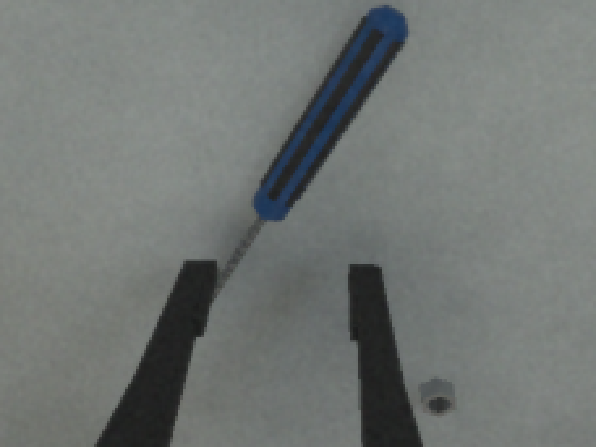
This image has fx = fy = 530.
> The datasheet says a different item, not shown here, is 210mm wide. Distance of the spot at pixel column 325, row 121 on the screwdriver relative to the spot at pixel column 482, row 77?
46mm
